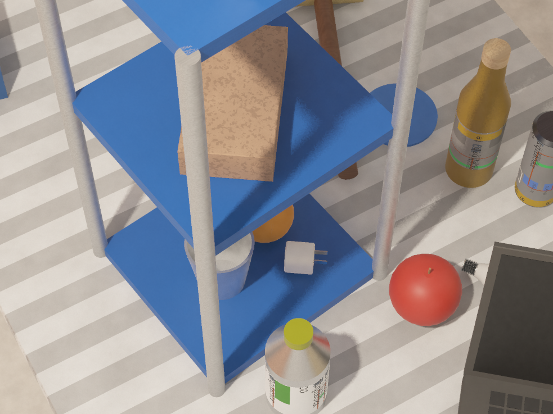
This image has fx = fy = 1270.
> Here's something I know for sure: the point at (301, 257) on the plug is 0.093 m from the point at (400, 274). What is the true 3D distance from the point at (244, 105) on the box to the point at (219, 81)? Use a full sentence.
The Euclidean distance from the point at (244, 105) on the box to the point at (219, 81) measures 0.031 m.
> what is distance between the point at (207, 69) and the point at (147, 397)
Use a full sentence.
A straight line from the point at (207, 69) to the point at (147, 397) would be 0.322 m long.
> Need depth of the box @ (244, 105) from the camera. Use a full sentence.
Along the camera's viewing axis, the box @ (244, 105) is 0.974 m out.
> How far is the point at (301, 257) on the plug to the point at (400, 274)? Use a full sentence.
The direct distance between the point at (301, 257) on the plug and the point at (400, 274) works out to 0.093 m.
